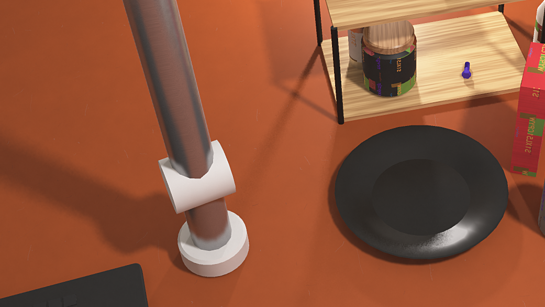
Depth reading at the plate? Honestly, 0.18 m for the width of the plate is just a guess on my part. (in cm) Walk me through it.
Actual size ~ 23.5 cm
Opposite edges: (334, 192), (508, 192)
Size in pixels = 508 - 334 = 174 px
Focal length ~ 920 px
Depth = focal length * actual size / size in pixels = 920 * 23.5 / 174 = 124.3 cm
